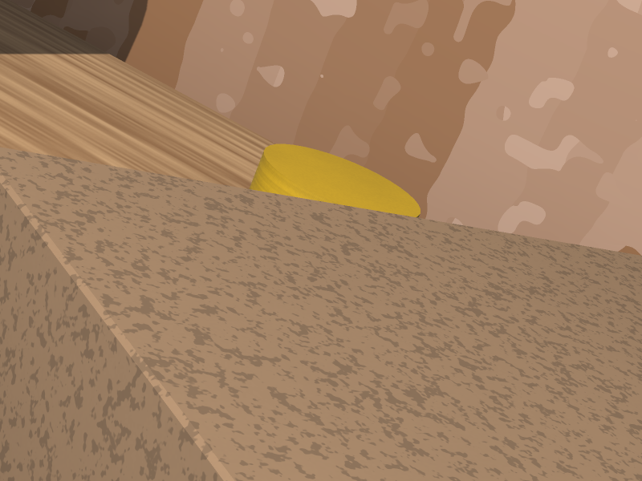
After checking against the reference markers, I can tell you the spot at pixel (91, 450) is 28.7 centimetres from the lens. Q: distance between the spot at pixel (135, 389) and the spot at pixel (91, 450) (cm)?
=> 2.1 centimeters
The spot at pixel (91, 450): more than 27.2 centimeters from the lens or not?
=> Yes
